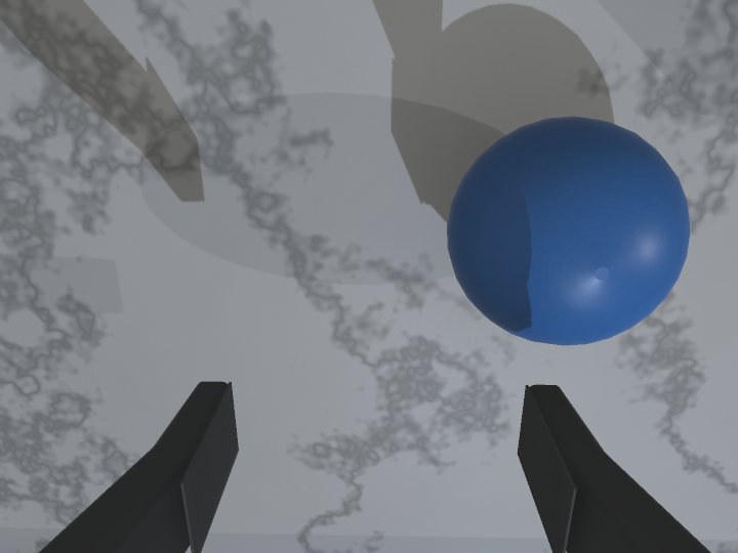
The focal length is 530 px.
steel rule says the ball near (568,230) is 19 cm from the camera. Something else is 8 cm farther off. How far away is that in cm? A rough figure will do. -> 27
